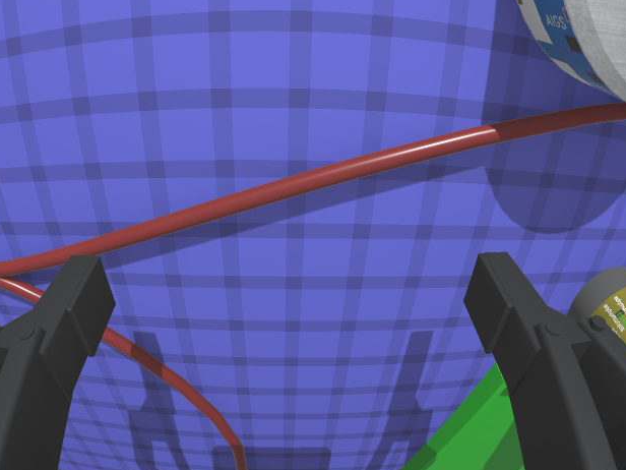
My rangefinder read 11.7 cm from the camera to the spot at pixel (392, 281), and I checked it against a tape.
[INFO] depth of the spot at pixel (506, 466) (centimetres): 19.7
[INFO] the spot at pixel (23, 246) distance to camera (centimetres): 10.4
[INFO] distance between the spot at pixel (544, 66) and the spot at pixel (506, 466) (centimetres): 21.3
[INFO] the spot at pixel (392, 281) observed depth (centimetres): 11.7
